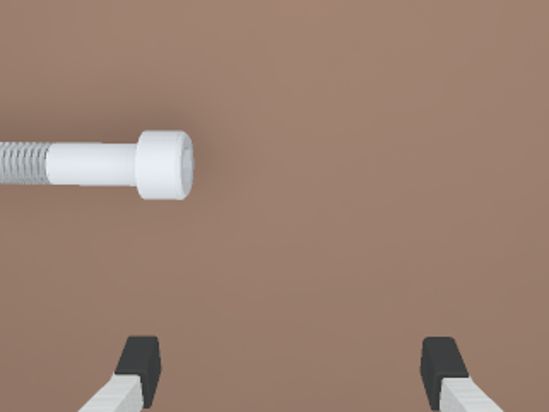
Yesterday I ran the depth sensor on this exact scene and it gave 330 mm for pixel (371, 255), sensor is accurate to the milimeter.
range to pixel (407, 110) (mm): 290
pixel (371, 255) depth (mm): 330
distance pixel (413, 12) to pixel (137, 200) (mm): 179
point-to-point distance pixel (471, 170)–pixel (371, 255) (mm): 73
